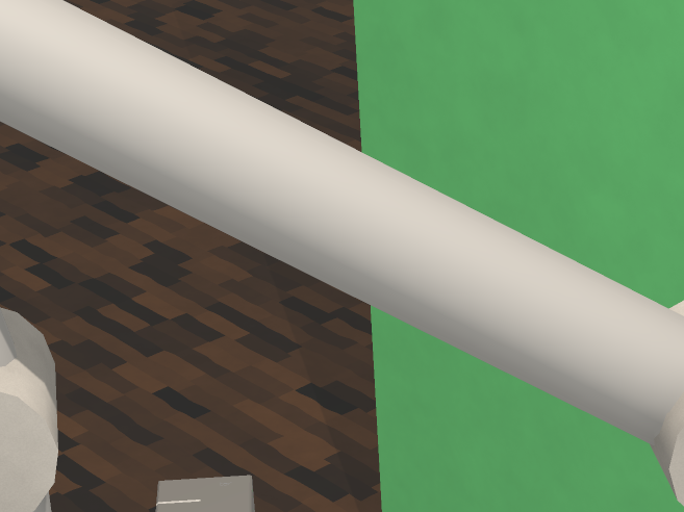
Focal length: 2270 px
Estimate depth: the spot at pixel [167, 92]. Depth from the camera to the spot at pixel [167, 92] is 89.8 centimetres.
89.8 centimetres, going by the figure you gave.
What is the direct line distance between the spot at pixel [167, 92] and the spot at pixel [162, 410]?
Straight line: 193.2 centimetres.
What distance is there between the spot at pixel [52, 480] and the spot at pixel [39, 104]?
17.6 centimetres
